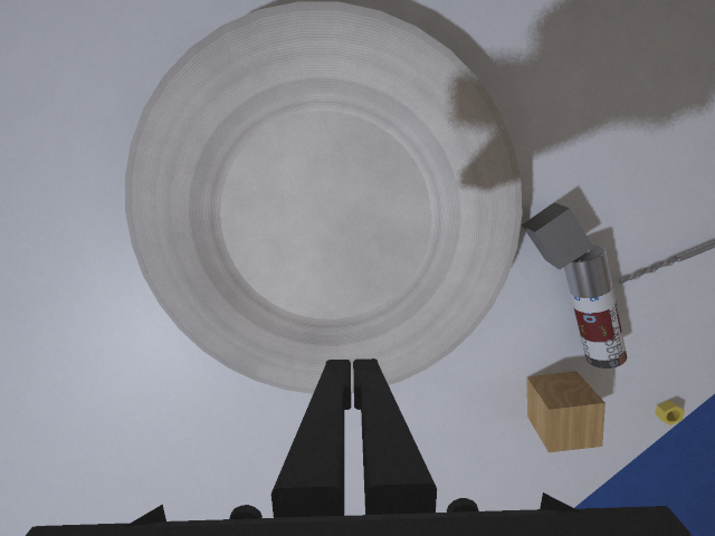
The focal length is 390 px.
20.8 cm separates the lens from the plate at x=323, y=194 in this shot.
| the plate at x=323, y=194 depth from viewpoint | 20.8 cm |
